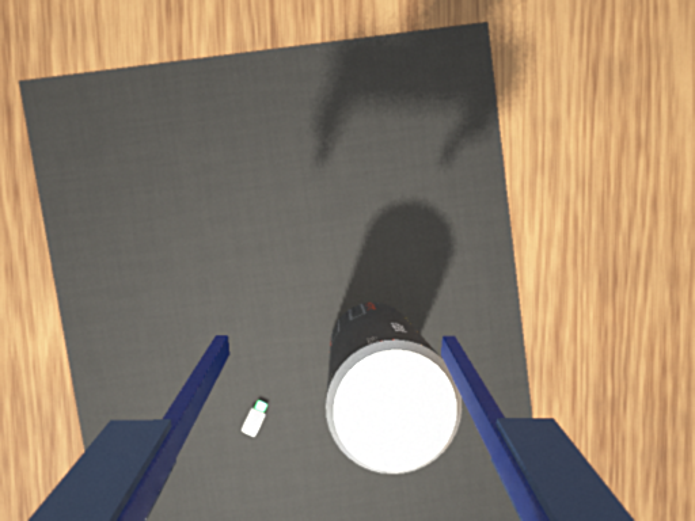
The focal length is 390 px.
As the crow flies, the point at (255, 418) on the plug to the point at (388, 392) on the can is 6 inches.
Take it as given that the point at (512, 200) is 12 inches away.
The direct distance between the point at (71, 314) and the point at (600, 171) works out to 17 inches.
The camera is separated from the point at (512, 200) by 12 inches.
